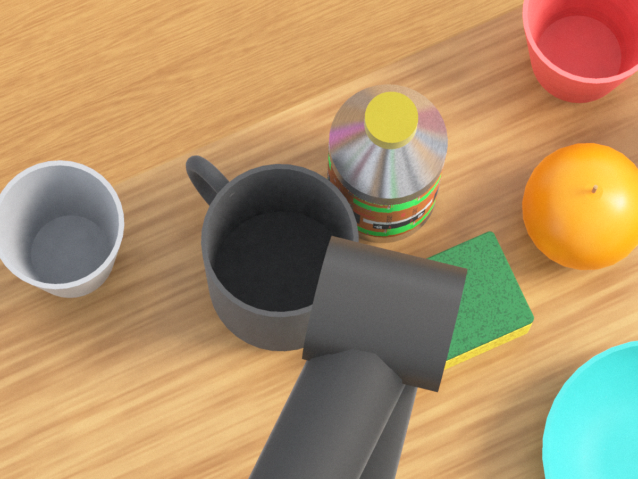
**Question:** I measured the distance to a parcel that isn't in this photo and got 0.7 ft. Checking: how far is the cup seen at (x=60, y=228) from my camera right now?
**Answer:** approx. 4.6 ft

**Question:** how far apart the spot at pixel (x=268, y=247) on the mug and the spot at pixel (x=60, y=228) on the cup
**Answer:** approx. 0.4 ft

